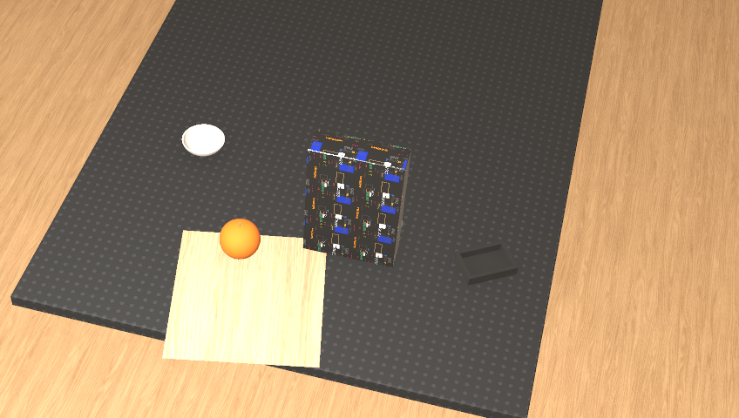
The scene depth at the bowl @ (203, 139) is 9 feet.
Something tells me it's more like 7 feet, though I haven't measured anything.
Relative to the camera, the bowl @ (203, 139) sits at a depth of 9 feet.
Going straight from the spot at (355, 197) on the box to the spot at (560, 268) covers 4 feet.
